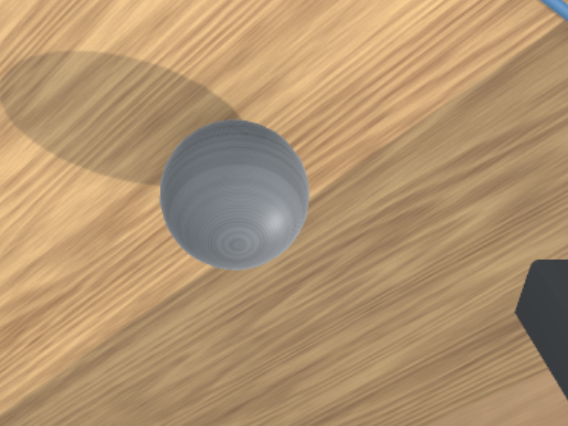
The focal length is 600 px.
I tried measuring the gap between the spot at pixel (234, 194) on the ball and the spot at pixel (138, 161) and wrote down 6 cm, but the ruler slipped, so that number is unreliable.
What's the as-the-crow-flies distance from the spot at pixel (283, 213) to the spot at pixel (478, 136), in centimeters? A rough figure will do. 7
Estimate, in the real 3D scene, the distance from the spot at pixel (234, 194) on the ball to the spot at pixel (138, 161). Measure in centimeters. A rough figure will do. 5
